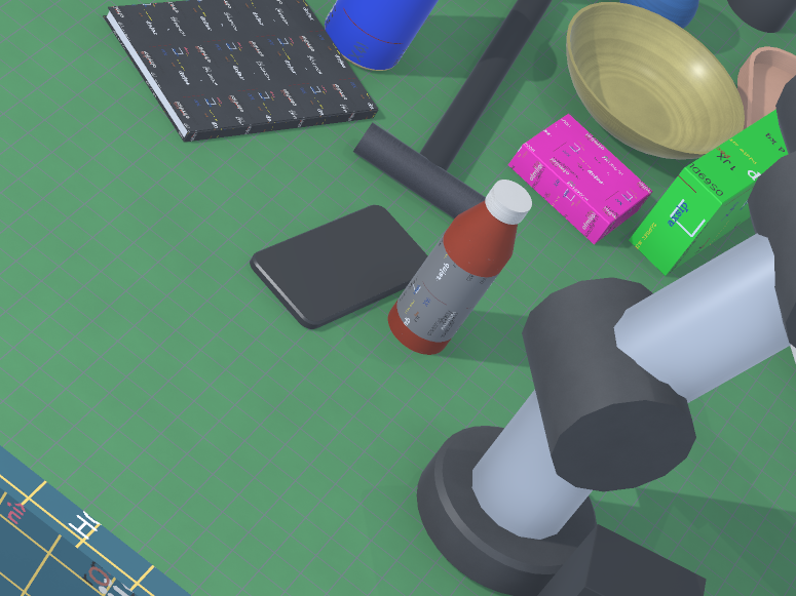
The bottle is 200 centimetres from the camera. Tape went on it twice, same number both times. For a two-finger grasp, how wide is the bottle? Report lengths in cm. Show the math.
Distance from the camera ≈ 200.0 cm (from the question)
Edge pixels: (435, 246), (490, 285)
Span in the image = sqrt((490 - 435)^2 + (285 - 246)^2) = 67 px
Focal length ≈ 2790 px
Actual span = distance from the camera * span in the image / focal length = 200.0 * 67 / 2790 = 4.8 cm
